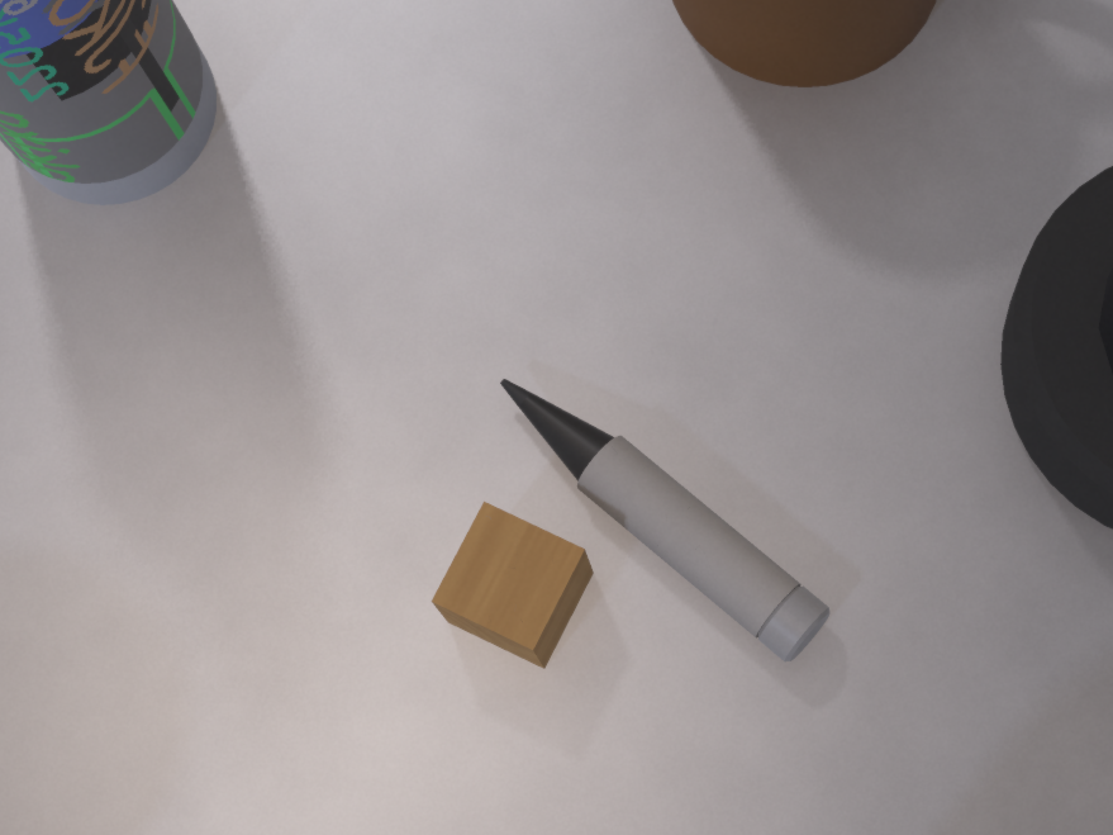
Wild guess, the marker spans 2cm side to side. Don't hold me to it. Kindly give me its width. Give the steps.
Distance from the camera ≈ 52.1 cm
Edges: (634, 536), (679, 483)
Size in the image = √((679 − 634)² + (536 − 483)²) = 70 px
Focal length ≈ 2040 px
Physical size = distance from the camera × size in the image / focal length = 52.1 × 70 / 2040 = 1.8 cm
